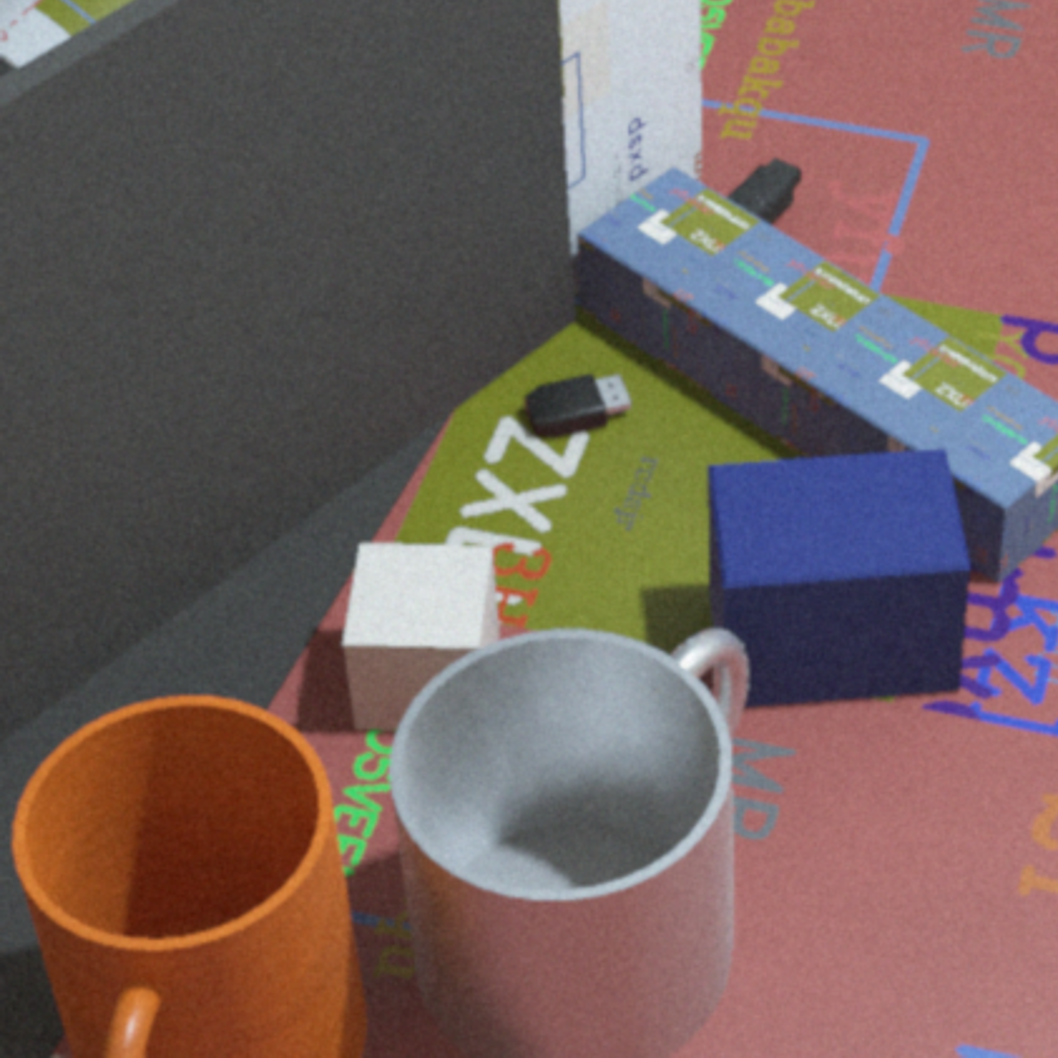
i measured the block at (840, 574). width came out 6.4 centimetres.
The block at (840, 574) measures 6.4 centimetres across.
